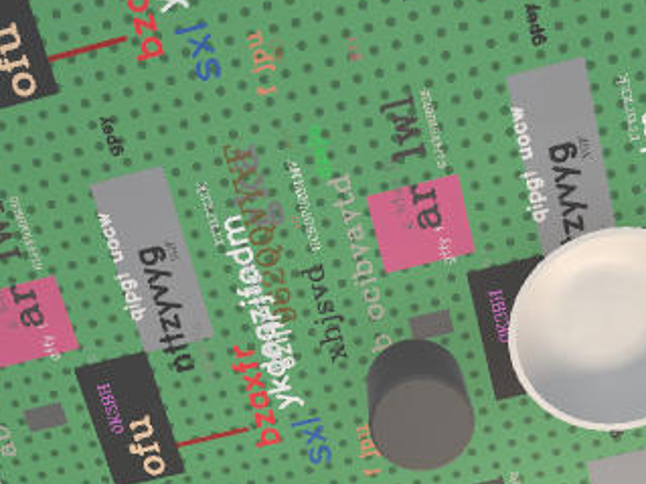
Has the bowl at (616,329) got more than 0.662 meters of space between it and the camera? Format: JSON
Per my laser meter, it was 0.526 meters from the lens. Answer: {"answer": false}
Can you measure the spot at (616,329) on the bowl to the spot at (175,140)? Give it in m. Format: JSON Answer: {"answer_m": 0.251}
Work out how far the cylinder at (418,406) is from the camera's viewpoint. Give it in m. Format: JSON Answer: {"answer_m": 0.488}
